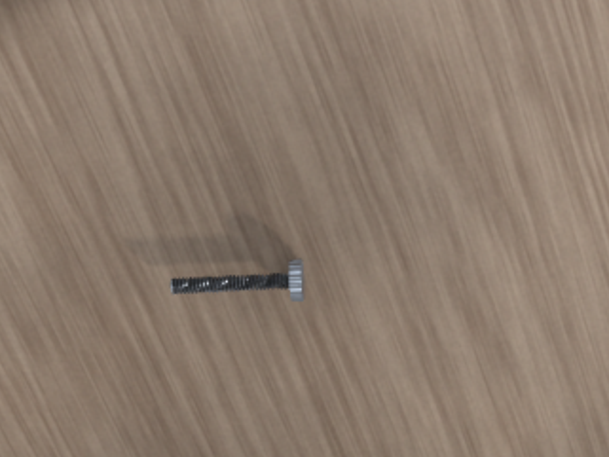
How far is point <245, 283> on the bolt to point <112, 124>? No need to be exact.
about 3 cm
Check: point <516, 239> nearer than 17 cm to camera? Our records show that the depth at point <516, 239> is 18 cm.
no
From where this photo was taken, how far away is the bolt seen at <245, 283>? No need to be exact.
about 18 cm
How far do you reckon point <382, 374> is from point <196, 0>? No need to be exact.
about 7 cm
